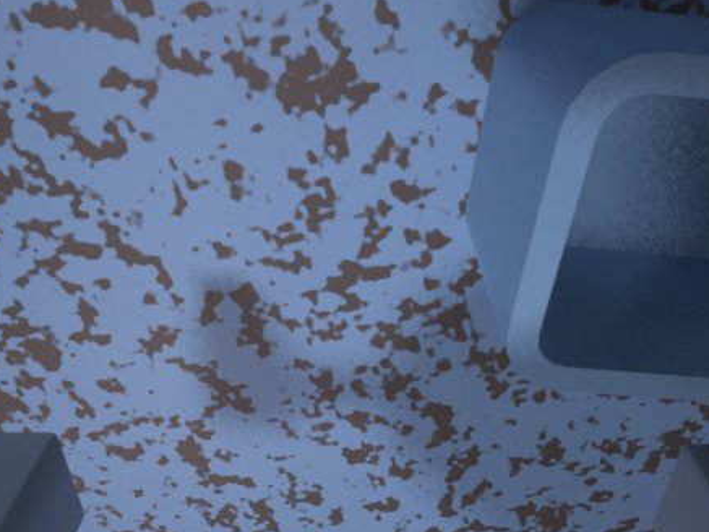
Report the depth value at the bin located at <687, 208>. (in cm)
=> around 14.1 cm
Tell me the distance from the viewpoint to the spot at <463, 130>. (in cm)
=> around 13.7 cm
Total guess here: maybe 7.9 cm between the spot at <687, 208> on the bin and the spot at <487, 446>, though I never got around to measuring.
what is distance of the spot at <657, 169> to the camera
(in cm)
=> around 13.7 cm
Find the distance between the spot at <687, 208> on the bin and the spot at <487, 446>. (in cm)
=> around 8.4 cm
